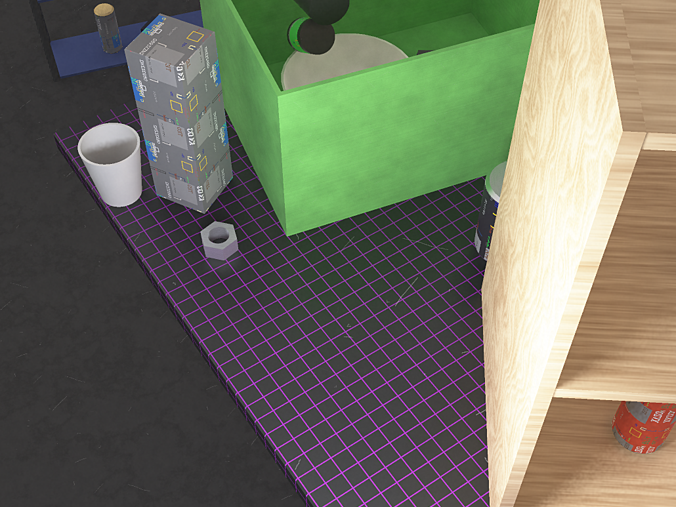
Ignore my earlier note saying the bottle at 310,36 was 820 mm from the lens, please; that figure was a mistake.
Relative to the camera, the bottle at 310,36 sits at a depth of 1123 mm.
